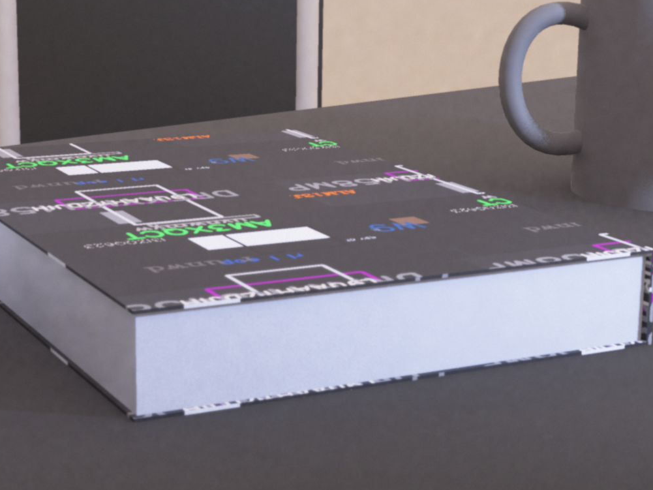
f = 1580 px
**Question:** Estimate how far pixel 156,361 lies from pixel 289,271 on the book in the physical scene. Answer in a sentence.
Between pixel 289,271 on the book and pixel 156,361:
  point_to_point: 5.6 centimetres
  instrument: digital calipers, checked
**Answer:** Measured in 3D, the distance from pixel 289,271 on the book to pixel 156,361 is 5.6 centimetres.

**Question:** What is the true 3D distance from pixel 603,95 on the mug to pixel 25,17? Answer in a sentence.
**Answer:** Between pixel 603,95 on the mug and pixel 25,17, the distance is 153.3 centimetres.

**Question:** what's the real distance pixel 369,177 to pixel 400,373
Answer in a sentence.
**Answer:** The segment joining pixel 369,177 and pixel 400,373 has a length of 15.8 centimetres.

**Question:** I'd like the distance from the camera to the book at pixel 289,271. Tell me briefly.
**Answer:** The depth of the book at pixel 289,271 is 46.7 centimetres.

